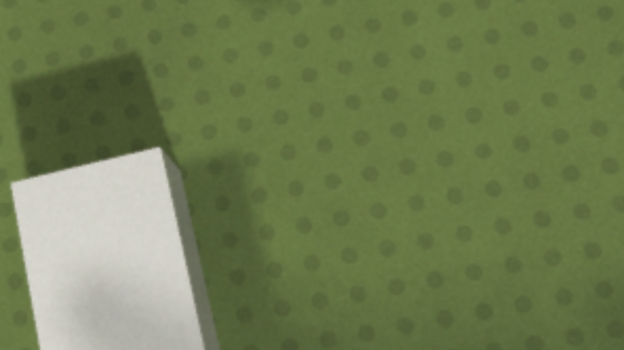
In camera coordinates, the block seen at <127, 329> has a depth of 17.3 cm.
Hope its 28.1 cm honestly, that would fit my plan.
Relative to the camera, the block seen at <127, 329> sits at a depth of 17.3 cm.
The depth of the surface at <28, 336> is 20.3 cm.
